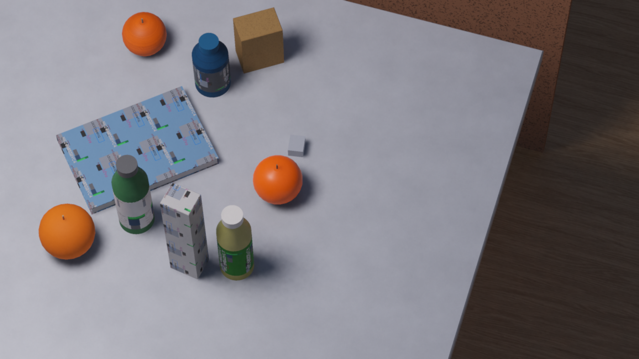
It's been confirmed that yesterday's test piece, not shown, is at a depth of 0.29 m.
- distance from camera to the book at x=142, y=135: 2.89 m
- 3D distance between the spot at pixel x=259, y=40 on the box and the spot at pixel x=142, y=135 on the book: 0.22 m
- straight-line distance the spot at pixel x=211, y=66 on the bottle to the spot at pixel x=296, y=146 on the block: 0.17 m
